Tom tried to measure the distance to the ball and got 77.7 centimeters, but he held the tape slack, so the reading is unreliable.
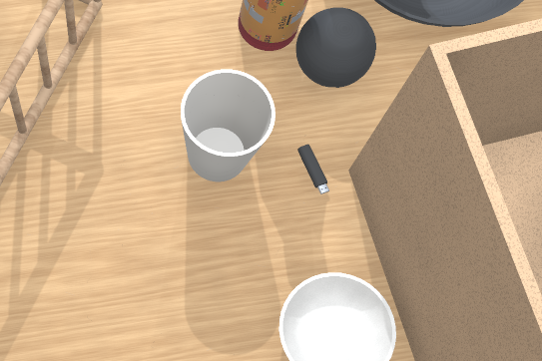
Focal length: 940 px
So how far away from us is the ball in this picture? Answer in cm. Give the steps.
Real size ≈ 6.4 cm
Edge pixels: (301, 30), (370, 64)
Size in pixels = √((370 − 301)² + (64 − 30)²) = 77 px
Distance = focal length × real size ÷ size in pixels = 940 × 6.4 ÷ 77 = 78.1 cm
